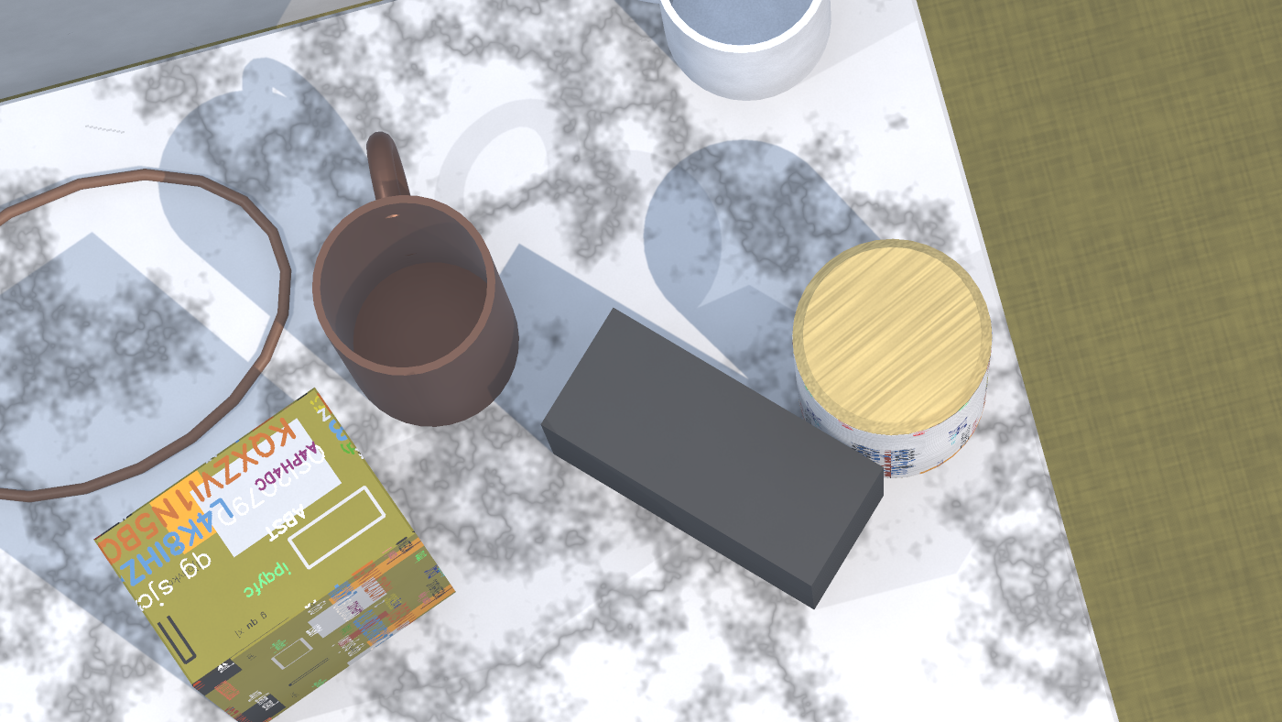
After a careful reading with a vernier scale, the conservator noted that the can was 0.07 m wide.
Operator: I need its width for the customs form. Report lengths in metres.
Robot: 0.07 m
